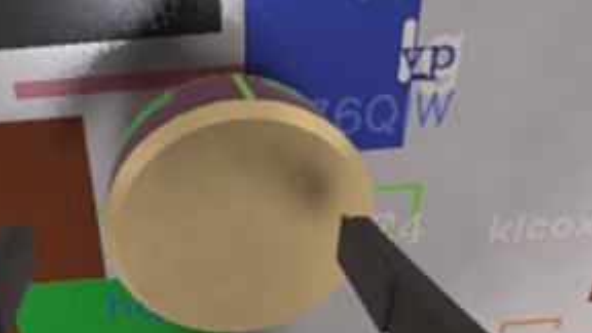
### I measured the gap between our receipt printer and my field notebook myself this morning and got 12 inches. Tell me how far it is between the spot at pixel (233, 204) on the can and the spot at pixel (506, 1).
About 4.5 inches, straight-line.

